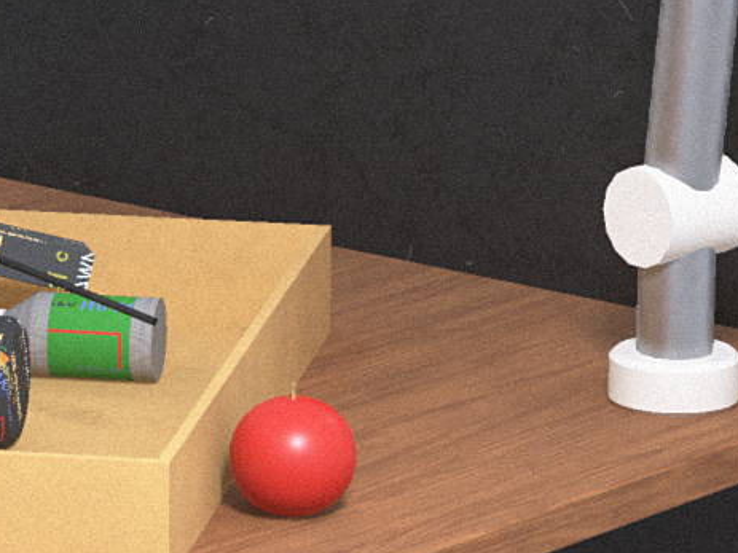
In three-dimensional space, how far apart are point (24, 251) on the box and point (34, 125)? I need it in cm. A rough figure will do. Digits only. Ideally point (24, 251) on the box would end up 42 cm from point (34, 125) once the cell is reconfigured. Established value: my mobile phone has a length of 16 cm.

54

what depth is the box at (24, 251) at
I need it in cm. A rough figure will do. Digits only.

444

